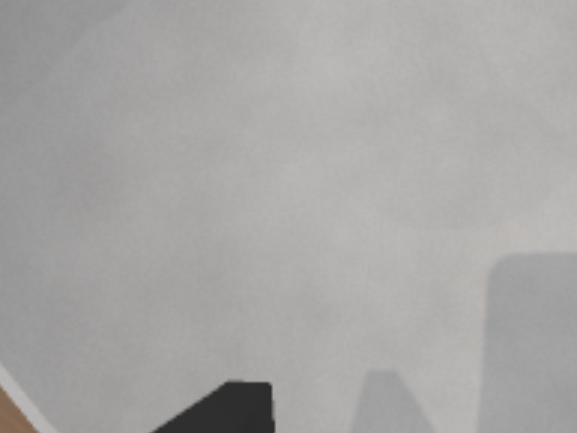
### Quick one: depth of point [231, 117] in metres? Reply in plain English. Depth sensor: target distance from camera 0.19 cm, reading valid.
It looks closer to 0.187 m, so I'd double-check that 0.19 cm.

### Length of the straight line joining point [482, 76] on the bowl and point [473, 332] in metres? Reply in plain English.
My estimate is 0.061 m.

